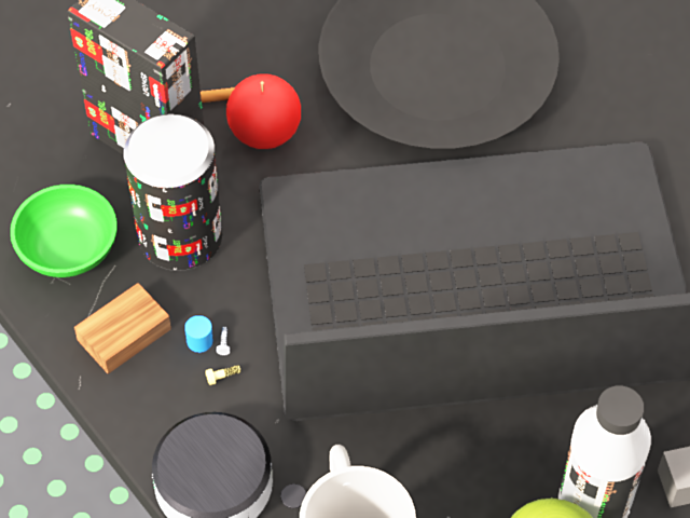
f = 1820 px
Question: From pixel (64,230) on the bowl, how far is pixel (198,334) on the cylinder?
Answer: 0.15 m

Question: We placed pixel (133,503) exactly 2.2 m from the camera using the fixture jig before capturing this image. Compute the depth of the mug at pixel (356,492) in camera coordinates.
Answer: 1.19 m

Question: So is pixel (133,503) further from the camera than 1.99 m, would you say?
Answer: yes

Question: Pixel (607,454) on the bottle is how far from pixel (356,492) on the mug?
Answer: 0.16 m

